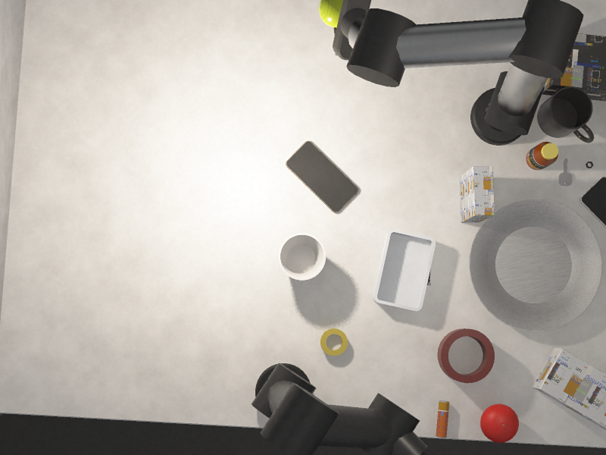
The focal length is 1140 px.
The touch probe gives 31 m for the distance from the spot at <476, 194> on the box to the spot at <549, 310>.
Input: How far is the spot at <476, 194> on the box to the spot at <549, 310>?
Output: That 31 m doesn't fit this picture. I'd estimate 31cm.
